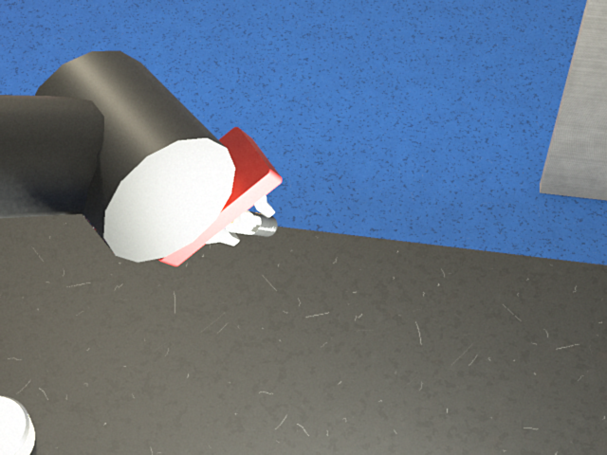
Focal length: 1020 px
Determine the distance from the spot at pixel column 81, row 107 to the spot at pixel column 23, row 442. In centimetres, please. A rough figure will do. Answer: Approximately 60 cm.
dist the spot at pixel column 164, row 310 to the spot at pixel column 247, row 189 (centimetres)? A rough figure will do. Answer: Approximately 55 cm.
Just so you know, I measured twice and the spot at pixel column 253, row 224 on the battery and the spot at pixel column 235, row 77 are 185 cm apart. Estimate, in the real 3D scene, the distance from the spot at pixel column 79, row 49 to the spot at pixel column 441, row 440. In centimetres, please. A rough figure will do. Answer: Approximately 188 cm.
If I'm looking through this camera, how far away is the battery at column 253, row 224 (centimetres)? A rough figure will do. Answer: Approximately 80 cm.
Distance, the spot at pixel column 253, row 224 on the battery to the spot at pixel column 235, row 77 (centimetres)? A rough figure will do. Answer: 185 cm.
